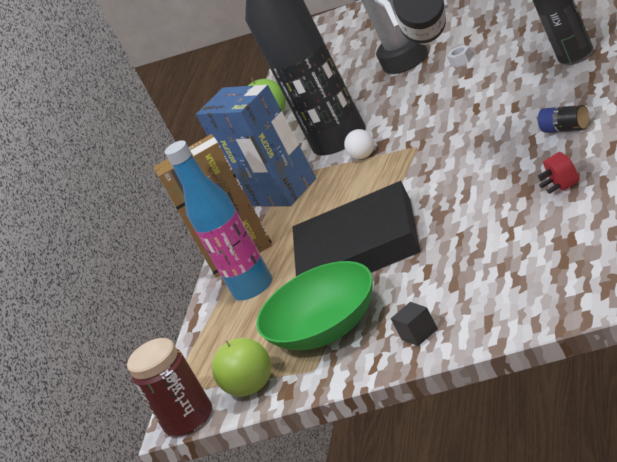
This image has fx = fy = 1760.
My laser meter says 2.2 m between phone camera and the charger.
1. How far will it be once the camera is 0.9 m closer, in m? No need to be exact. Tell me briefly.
That would be 1.3 m.
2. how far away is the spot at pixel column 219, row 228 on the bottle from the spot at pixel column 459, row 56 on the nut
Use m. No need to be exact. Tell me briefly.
Straight line: 0.6 m.
